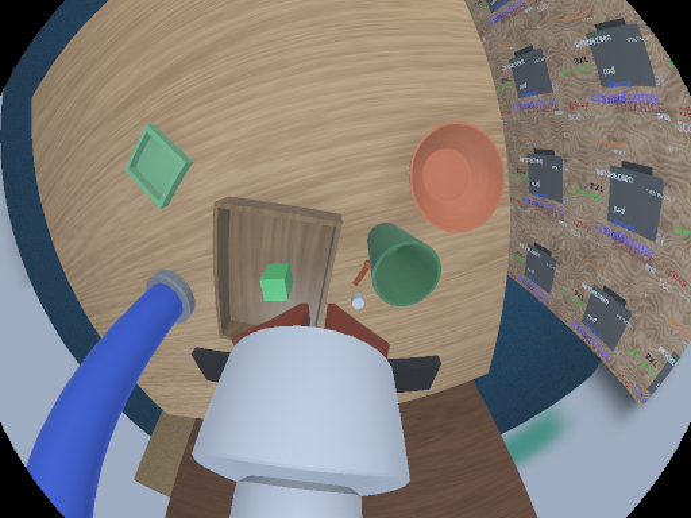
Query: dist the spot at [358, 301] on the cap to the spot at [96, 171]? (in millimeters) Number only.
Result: 476
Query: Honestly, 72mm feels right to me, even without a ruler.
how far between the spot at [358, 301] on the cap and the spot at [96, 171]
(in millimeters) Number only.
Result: 476
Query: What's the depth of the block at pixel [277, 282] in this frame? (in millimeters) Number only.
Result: 258
